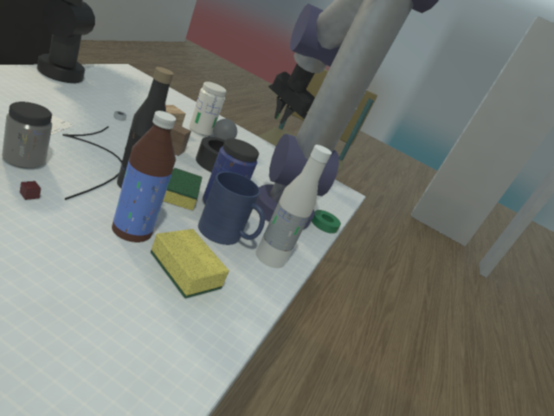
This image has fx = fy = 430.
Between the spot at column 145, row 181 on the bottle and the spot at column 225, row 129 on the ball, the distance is 0.54 metres.
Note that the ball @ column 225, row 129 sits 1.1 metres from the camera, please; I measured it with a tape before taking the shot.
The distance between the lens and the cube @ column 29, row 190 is 0.64 metres.
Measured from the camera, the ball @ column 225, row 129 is 1.1 metres away.
